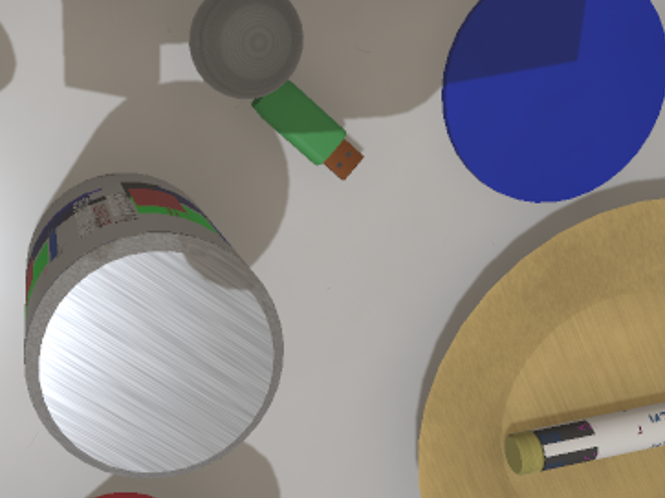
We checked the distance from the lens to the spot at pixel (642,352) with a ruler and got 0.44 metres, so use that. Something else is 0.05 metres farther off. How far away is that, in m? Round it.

0.49

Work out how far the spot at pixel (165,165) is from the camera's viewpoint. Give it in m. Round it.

0.36

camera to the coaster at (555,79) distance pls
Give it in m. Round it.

0.4

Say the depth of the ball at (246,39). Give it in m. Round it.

0.32

